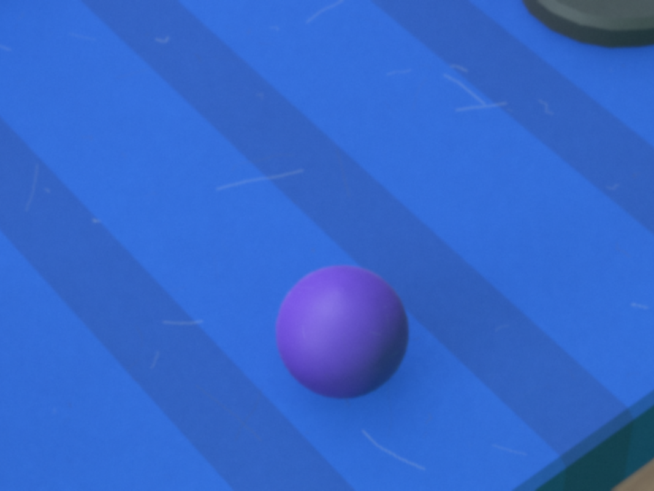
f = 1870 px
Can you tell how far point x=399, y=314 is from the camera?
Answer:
Roughly 383 millimetres.
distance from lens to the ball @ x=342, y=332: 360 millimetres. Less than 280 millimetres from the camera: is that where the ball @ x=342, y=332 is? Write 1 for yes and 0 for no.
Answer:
0
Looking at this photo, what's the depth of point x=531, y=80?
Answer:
Roughly 437 millimetres.
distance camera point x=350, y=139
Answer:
Roughly 426 millimetres.
